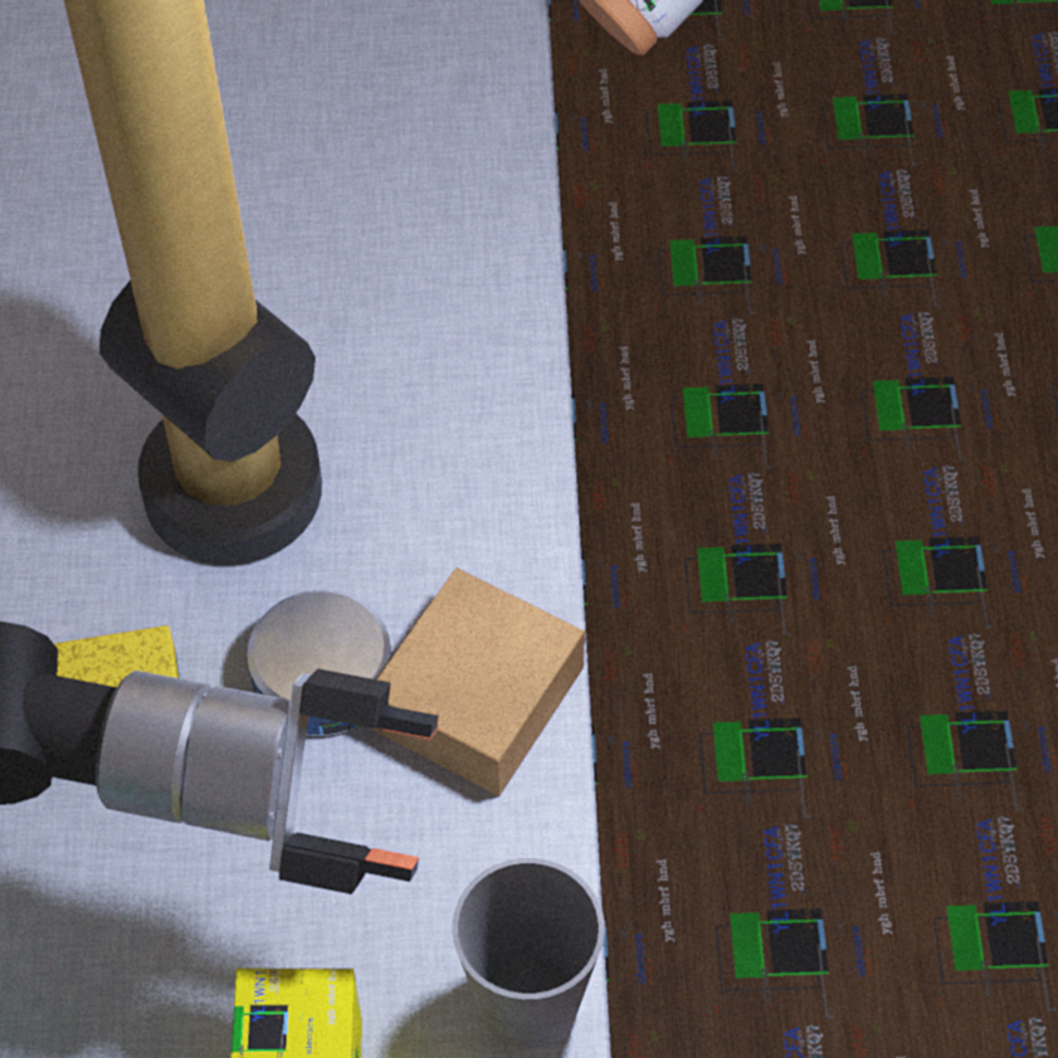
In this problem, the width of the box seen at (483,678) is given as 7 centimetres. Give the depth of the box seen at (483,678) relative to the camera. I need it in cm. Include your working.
Actual size = 7.0 cm (given)
Endpoints: (404, 641), (550, 718)
Size in the image = √((550 − 404)² + (718 − 641)²) = 165 px
Focal length ≈ 2480 px
Depth = focal length × actual size / size in the image = 2480 × 7.0 / 165 = 105.2 cm
